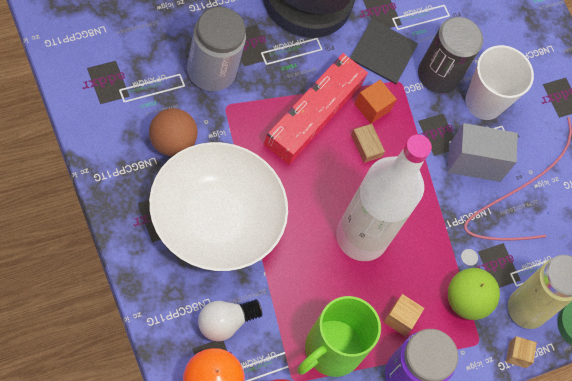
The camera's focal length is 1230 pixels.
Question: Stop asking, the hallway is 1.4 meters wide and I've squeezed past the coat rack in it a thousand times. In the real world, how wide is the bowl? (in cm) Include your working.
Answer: Distance ≈ 165.8 cm
Edges: (150, 206), (287, 206)
Apparent span = 287 - 150 = 137 px
True span = distance · apparent span / focal length = 165.8 · 137 / 1230 = 18.5 cm
